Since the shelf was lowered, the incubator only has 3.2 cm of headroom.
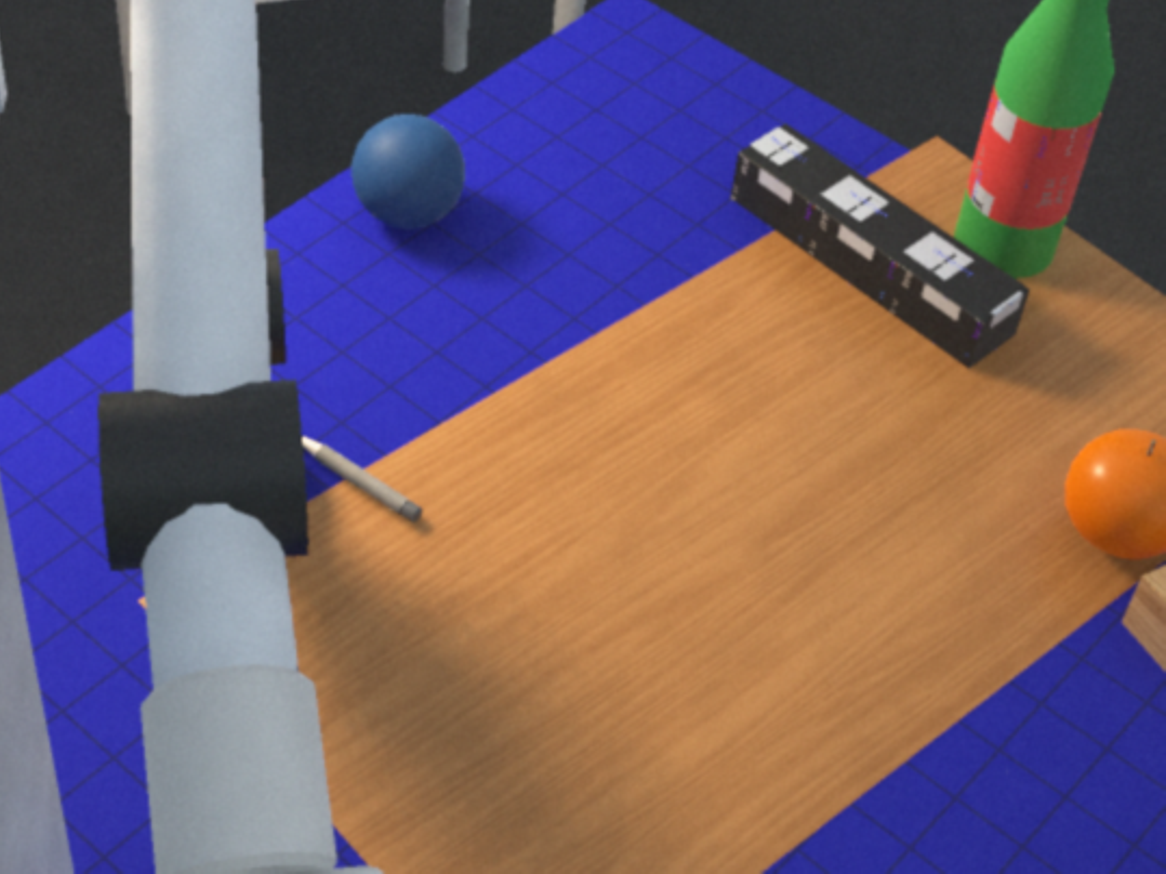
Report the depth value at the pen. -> The depth is 111.7 cm.
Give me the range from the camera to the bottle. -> 116.2 cm or so.
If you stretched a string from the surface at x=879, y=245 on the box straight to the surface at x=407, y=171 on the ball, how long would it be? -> approx 27.2 cm
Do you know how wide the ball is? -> roughly 6.4 cm
